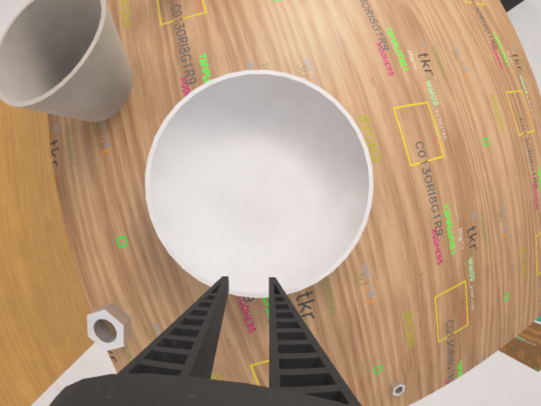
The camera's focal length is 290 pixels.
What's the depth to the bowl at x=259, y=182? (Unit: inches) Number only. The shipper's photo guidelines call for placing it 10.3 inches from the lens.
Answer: 8.1
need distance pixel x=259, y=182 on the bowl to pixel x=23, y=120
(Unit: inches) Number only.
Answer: 28.4
